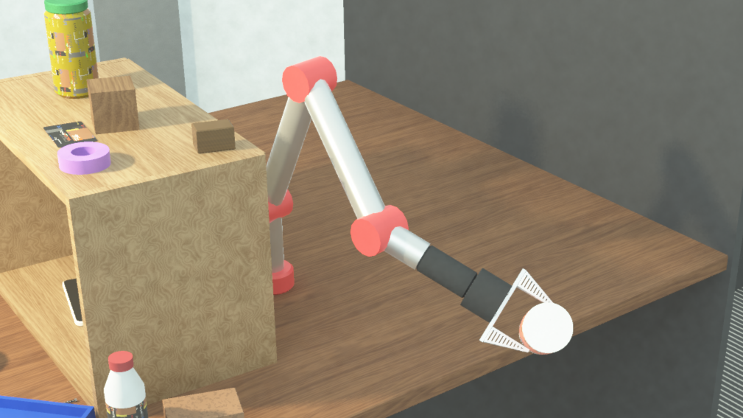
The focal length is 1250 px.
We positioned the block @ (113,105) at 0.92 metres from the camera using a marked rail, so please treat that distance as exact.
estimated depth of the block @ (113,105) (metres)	0.92
